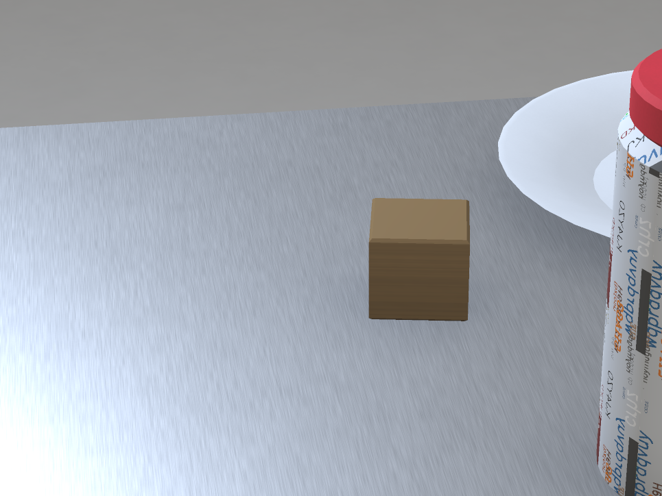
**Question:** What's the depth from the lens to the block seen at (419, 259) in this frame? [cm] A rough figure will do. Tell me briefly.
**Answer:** Somewhere near 77 centimeters.

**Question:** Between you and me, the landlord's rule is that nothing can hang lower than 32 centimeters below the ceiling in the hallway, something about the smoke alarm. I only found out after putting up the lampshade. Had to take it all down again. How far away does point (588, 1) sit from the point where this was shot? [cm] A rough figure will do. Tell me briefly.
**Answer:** Close to 343 centimeters.

